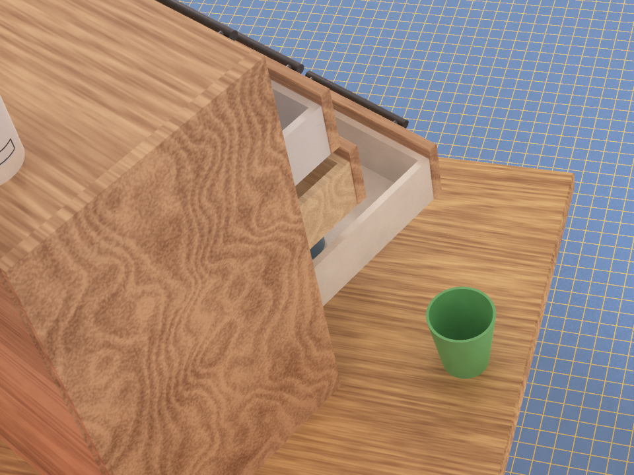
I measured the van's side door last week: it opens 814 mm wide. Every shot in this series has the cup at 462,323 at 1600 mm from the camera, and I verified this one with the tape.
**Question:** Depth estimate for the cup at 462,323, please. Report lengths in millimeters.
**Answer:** The stated value is 1600 mm.

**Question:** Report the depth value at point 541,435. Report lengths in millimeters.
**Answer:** The depth is 2479 mm.

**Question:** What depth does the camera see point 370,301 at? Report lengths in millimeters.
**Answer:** That's 1686 mm.

